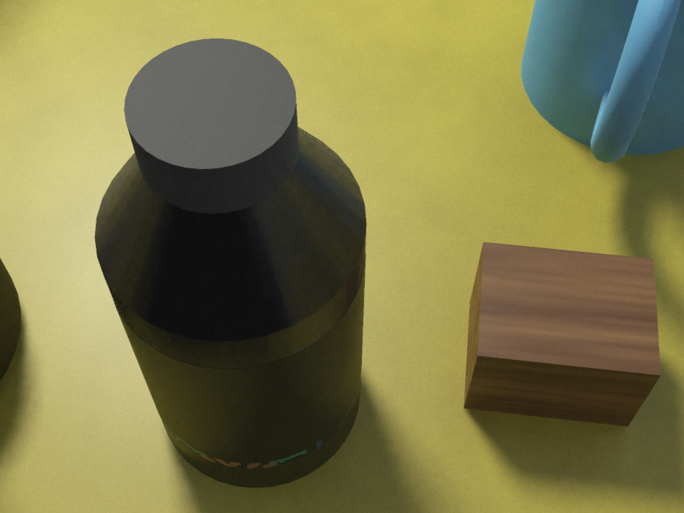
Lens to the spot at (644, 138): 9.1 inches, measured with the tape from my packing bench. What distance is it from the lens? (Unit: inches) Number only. 9.1
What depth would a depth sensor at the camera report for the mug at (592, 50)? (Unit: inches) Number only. 8.5
